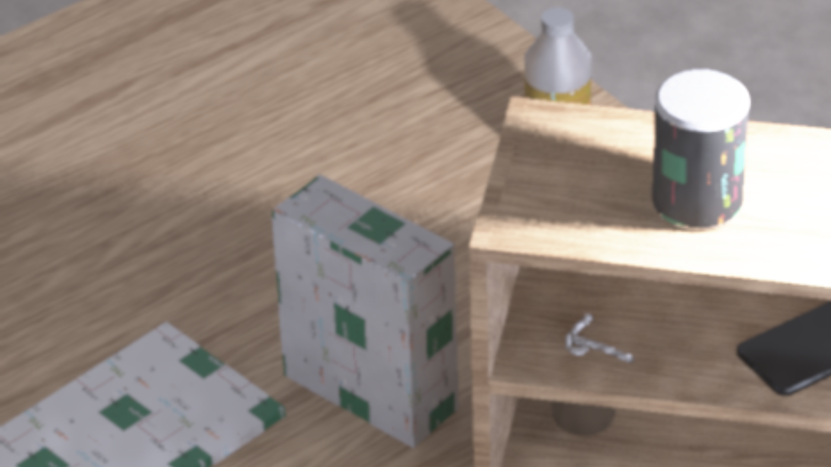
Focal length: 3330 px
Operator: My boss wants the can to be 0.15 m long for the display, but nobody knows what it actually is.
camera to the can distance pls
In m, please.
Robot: 2.6
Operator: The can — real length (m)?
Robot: 0.13
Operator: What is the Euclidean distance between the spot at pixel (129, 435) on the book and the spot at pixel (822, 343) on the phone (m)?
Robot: 0.61
